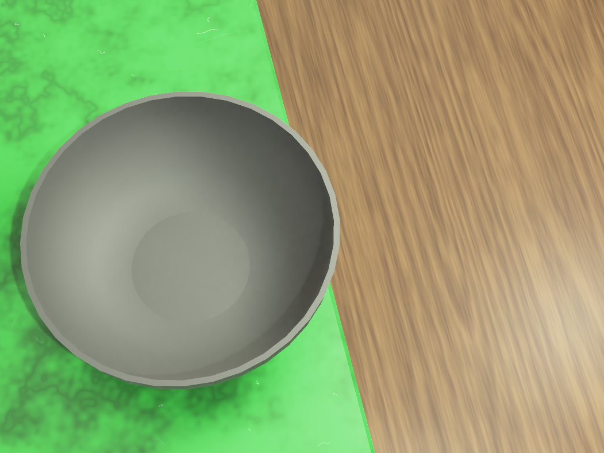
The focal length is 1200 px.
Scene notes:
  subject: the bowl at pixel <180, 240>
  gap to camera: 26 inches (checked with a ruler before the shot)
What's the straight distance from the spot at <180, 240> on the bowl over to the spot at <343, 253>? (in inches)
38

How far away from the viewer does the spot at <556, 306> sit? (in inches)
62.2

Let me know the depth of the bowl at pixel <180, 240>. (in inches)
26

